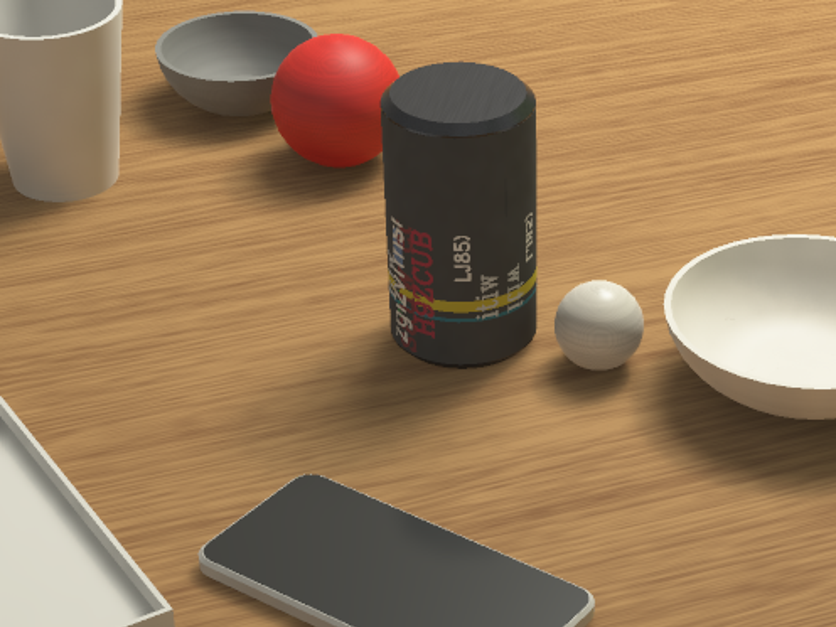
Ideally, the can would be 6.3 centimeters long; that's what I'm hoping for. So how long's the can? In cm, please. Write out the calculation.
Distance from the camera ~ 100.9 cm
Endpoints: (457, 62), (461, 368)
Apparent span = sqrt((461 - 457)**2 + (368 - 62)**2) = 306 px
Focal length ~ 2310 px
Actual span = distance from the camera * apparent span / focal length = 100.9 * 306 / 2310 = 13.4 cm
